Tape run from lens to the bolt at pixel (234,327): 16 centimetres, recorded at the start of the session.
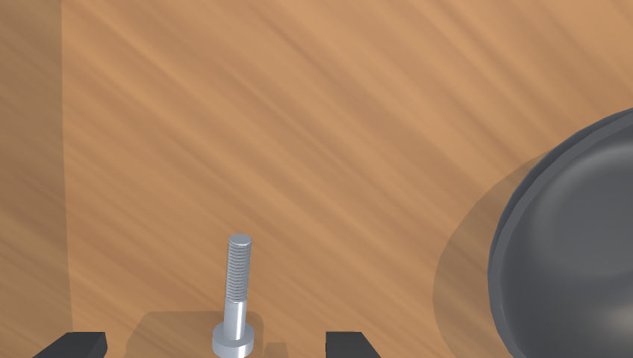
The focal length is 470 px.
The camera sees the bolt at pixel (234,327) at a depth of 16 centimetres.
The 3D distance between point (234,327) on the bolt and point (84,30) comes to 10 centimetres.
